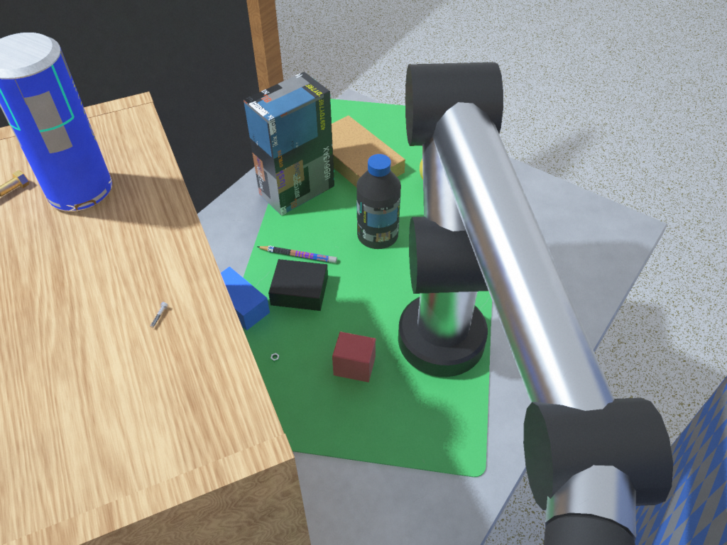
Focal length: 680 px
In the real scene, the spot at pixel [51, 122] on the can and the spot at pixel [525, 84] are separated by 2.334 m, point to point.
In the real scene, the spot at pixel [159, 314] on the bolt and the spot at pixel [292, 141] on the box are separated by 0.499 m, point to point.
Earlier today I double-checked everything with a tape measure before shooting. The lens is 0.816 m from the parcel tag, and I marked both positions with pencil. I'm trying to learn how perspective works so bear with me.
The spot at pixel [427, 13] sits 2.9 m from the camera.
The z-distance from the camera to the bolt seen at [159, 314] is 0.482 m.
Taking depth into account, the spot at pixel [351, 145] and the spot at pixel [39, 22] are 0.473 m apart.
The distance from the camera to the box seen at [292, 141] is 0.931 m.
